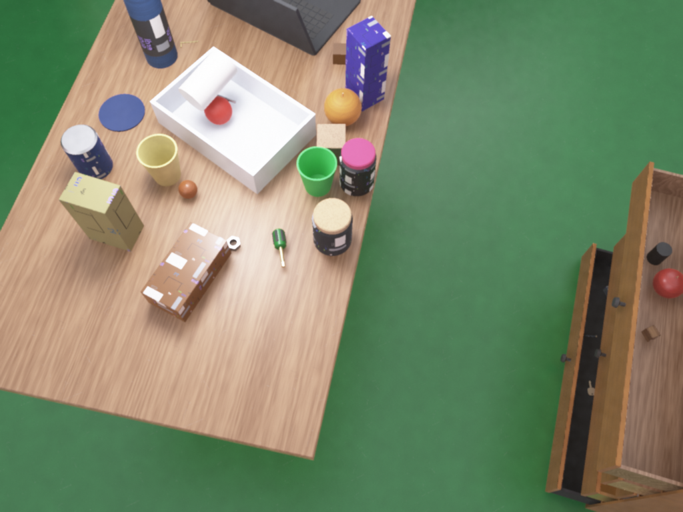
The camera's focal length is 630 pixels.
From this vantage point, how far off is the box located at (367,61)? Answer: Depth: 1.31 m.
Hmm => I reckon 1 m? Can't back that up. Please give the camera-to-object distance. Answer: Close to 1.31 m.
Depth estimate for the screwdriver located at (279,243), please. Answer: Close to 1.28 m.
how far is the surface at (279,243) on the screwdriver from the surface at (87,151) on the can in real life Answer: It's about 0.43 m.
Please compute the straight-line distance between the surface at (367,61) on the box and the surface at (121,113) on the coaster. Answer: It comes to 0.58 m.
